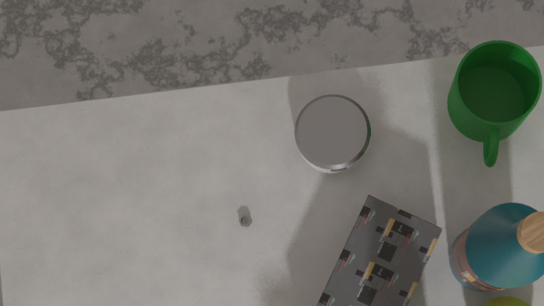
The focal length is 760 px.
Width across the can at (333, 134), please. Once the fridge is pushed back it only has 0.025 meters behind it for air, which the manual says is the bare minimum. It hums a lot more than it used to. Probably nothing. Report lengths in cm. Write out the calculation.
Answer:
Distance: about 84.4 cm
Edges: (294, 134), (370, 134)
Apparent size = 370 - 294 = 76 px
True size = distance * apparent size / focal length = 84.4 * 76 / 760 = 8.4 cm
